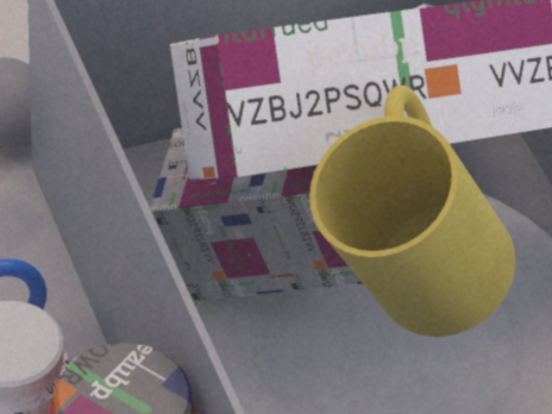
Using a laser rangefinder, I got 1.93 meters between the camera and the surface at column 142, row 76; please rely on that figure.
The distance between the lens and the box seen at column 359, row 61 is 1.69 meters.
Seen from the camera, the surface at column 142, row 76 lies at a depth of 1.93 meters.
